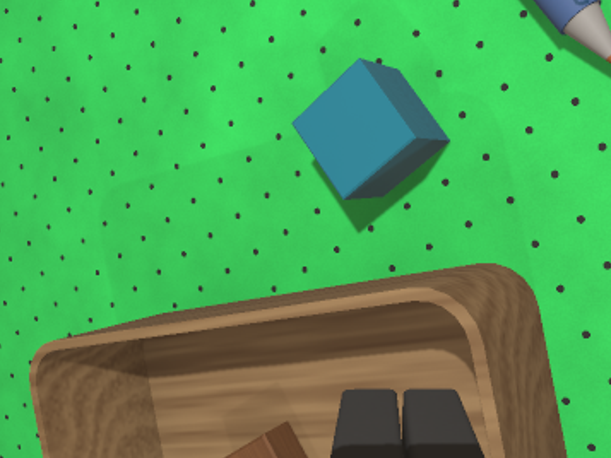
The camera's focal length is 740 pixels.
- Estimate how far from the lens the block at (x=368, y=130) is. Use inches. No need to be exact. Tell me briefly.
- The depth of the block at (x=368, y=130) is 10 inches.
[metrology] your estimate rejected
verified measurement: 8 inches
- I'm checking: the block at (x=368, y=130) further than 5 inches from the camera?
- Yes.
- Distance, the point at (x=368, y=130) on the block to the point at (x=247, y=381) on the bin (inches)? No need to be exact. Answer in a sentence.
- The distance from the point at (x=368, y=130) on the block to the point at (x=247, y=381) on the bin is 4 inches.
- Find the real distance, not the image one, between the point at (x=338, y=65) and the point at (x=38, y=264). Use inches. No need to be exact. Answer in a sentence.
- From the point at (x=338, y=65) to the point at (x=38, y=264) it is 6 inches.
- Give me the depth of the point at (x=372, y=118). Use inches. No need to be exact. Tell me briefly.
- The point at (x=372, y=118) sits 8 inches from the camera.
